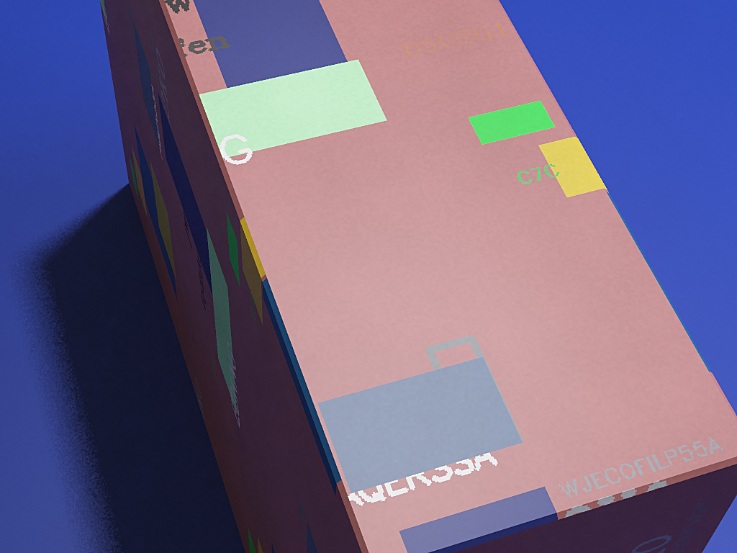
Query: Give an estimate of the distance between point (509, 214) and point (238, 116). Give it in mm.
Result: 51
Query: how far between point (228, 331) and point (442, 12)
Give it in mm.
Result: 79
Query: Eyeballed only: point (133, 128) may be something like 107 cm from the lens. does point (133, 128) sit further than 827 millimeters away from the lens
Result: no
